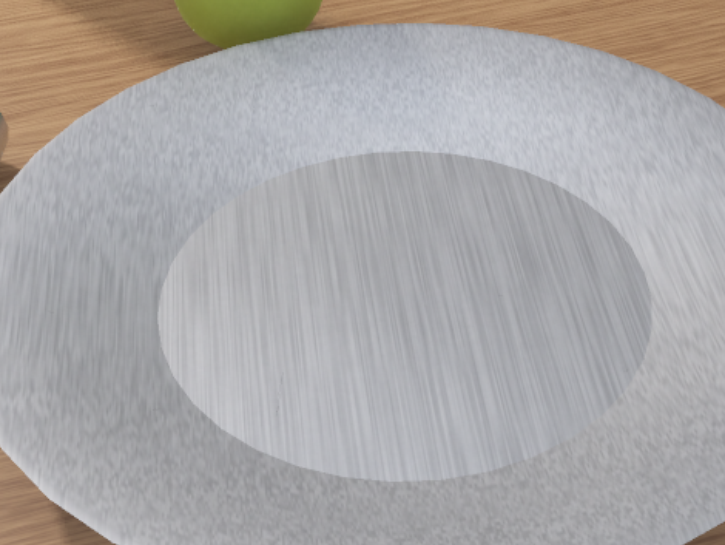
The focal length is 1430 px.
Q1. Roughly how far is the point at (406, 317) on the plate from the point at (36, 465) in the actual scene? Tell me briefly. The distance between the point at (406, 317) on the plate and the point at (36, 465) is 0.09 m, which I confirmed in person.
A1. Using the given value, 0.09 m.

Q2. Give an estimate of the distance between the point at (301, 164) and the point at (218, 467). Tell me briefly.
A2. 0.105 m

